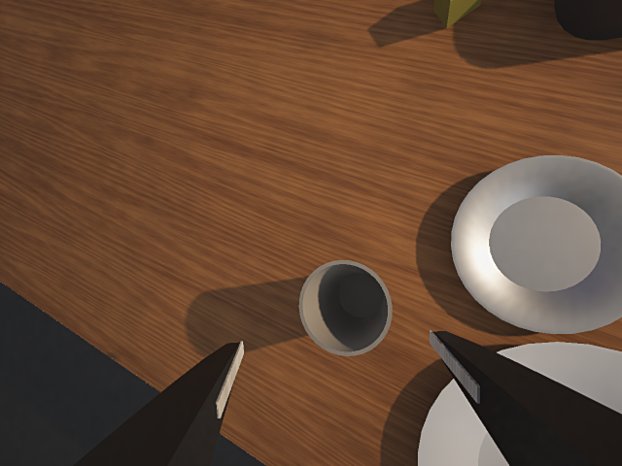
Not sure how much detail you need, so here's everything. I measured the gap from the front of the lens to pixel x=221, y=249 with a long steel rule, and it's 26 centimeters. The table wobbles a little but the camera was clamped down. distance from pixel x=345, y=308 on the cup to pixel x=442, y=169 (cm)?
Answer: ~11.4 centimeters
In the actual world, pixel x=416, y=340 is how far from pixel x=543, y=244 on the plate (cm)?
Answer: ~9.6 centimeters
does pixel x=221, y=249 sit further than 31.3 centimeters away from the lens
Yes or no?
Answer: no
